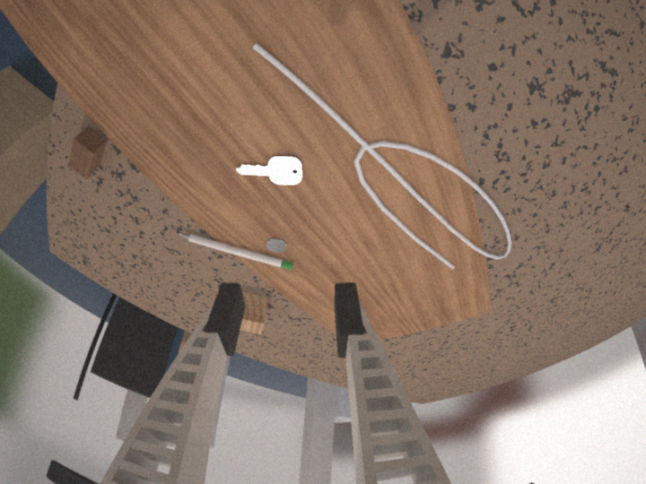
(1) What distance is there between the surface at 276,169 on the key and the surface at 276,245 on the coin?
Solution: The distance is about 8 centimetres.
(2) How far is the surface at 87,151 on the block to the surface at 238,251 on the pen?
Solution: Estimated: 16 centimetres.
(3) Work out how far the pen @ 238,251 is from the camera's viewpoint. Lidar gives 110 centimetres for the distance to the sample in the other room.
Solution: It's 26 centimetres away.
